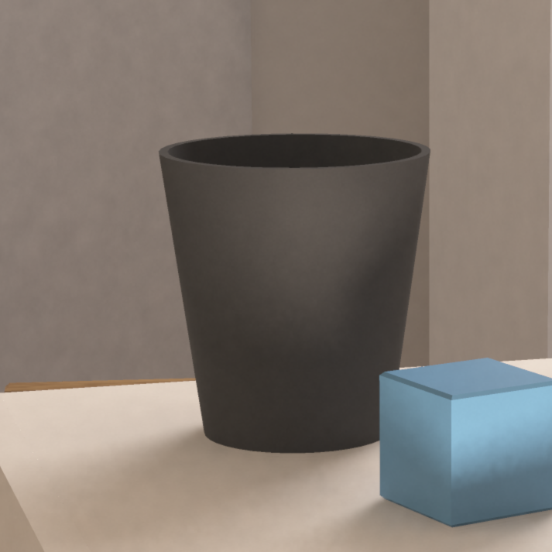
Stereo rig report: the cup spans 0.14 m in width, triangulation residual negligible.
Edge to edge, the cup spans 0.14 m.
